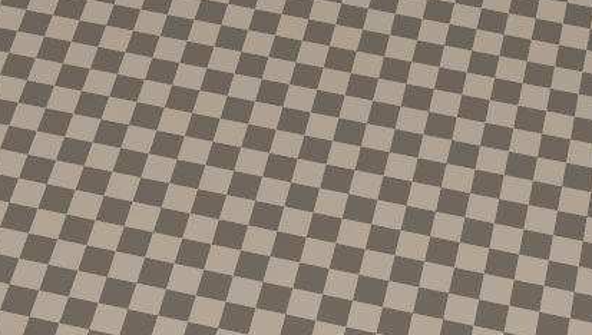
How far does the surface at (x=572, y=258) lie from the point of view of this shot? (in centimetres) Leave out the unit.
65.4
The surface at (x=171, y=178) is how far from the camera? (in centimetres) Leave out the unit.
67.1
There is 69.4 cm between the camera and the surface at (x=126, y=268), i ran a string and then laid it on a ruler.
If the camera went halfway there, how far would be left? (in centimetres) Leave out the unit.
34.7
